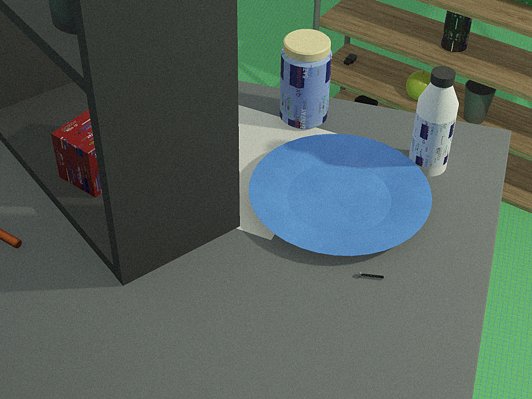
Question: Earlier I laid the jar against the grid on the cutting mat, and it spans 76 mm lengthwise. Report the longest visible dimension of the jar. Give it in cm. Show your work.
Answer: Actual size ≈ 7.6 cm (your figure)
So the length is 7.6 cm.
